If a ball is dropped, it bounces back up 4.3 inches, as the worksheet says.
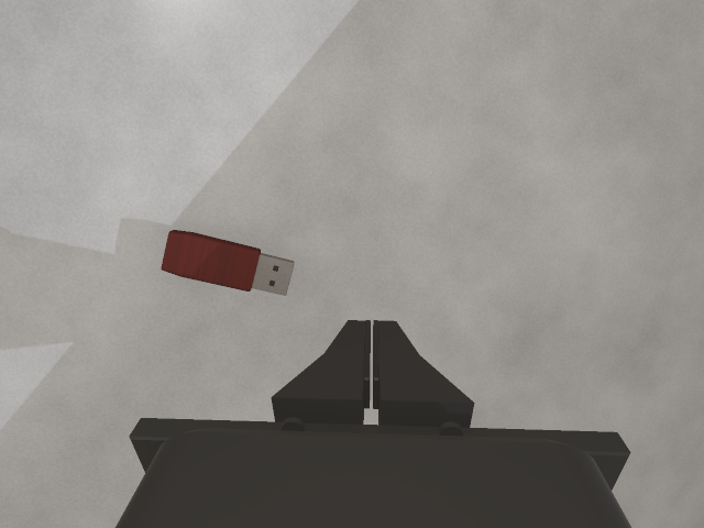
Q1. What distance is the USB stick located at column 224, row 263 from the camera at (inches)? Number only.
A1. 4.9

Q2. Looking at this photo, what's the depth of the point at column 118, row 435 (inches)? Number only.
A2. 5.3

